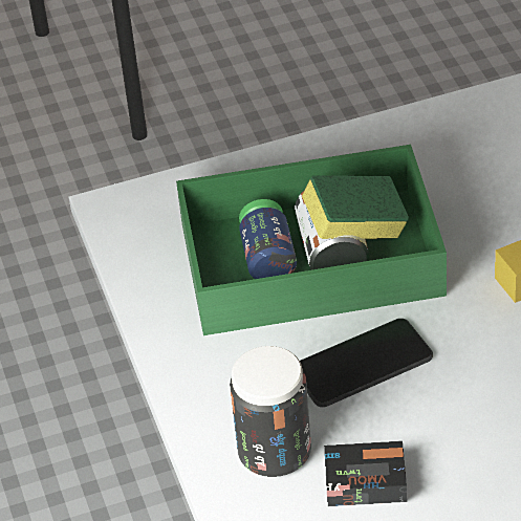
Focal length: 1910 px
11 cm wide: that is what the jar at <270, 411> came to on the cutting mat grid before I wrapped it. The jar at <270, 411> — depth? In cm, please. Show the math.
Real size = 11.0 cm (given)
Opposite edges: (233, 415), (308, 407)
Apparent size = sqrt((308 - 233)^2 + (415 - 407)^2) = 75 px
Distance = focal length * real size / apparent size = 1910 * 11.0 / 75 = 280.1 cm
